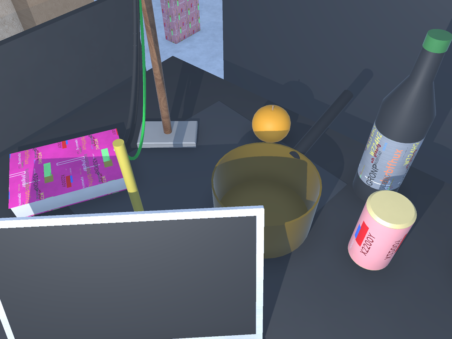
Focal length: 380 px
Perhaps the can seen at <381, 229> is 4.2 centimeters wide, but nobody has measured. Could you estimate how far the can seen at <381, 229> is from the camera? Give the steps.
Real size ≈ 6.3 cm
Endpoints: (360, 217), (401, 242)
Apparent size = sqrt((401 - 360)^2 + (242 - 217)^2) = 48 px
Depth = focal length * real size / apparent size = 380 * 6.3 / 48 = 49.9 cm
